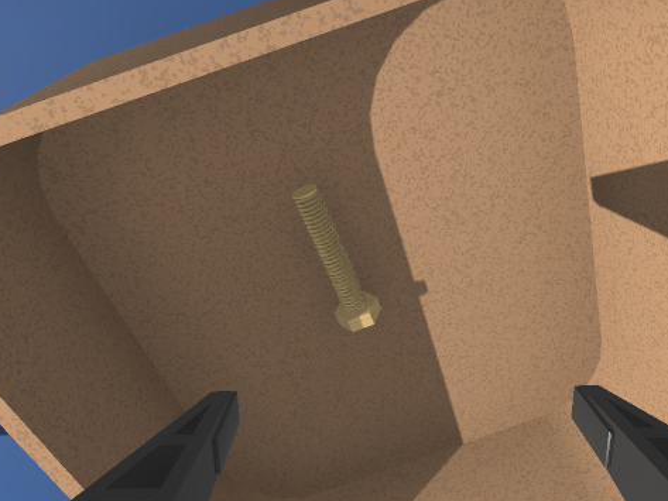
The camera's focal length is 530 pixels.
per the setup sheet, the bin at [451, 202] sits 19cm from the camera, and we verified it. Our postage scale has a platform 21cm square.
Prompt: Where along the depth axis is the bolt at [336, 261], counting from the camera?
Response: approximately 18cm

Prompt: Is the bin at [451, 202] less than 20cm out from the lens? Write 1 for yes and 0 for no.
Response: 1

